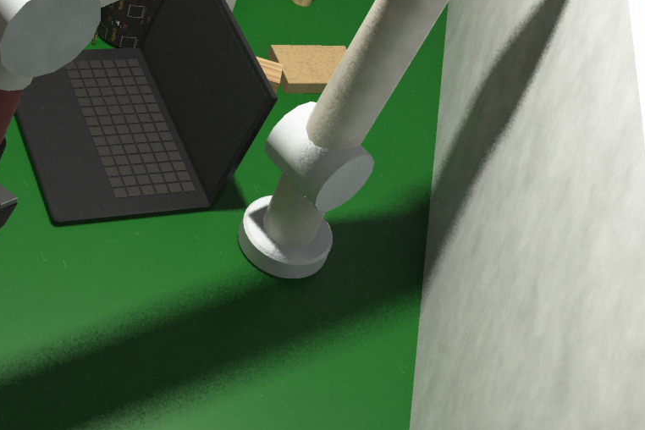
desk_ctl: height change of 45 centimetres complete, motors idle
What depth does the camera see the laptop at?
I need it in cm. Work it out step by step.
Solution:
True size ≈ 31.9 cm
Opposite edges: (36, 176), (256, 58)
Apparent size = √((256 − 36)² + (176 − 58)²) = 250 px
Focal length ≈ 1200 px
Distance = focal length × true size / apparent size = 1200 × 31.9 / 250 = 153.1 cm
